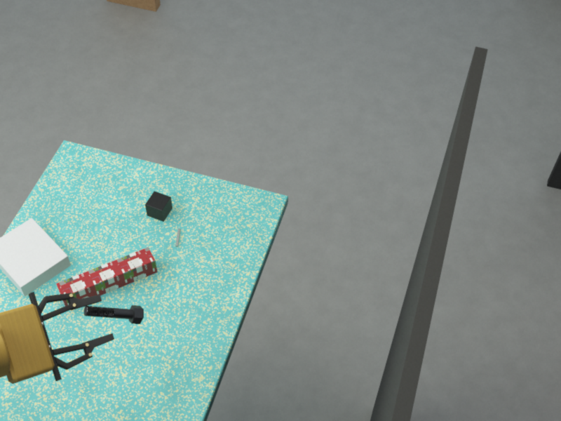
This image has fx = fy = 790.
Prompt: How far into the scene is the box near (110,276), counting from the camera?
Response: 1519 mm

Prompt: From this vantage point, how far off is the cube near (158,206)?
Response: 1629 mm

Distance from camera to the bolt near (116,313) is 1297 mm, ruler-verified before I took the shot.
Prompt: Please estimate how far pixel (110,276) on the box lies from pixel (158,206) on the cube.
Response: 206 mm

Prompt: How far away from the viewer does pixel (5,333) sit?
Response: 1186 mm

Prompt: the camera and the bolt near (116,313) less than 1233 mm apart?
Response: no

